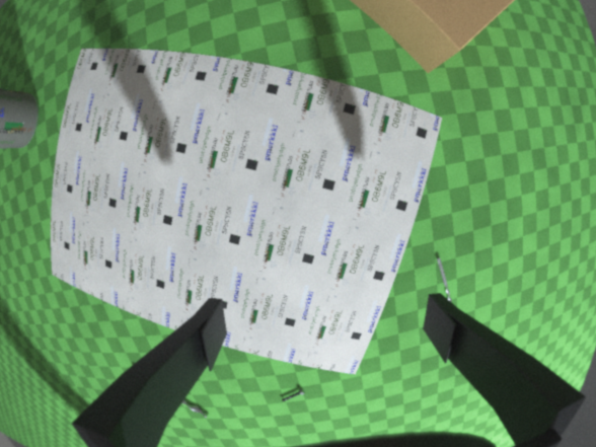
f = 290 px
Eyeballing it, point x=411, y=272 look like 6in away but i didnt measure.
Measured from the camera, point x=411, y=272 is 8in away.
